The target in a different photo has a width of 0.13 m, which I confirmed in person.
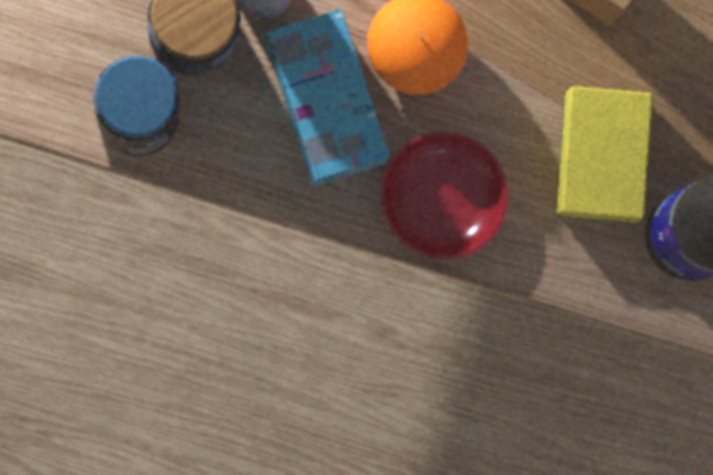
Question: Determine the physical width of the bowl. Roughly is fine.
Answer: ~0.1 m

